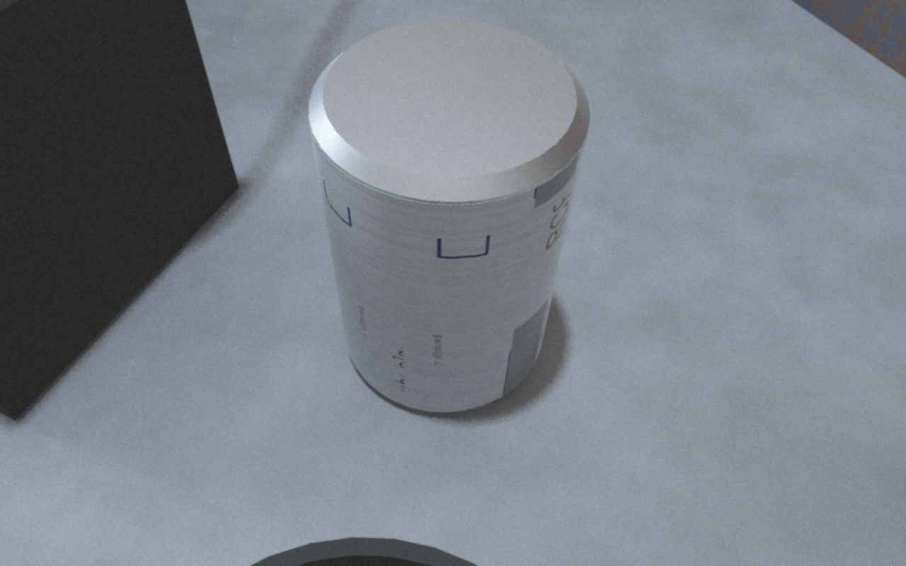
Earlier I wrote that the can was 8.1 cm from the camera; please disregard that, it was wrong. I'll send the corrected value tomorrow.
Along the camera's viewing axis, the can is 16.9 cm out.
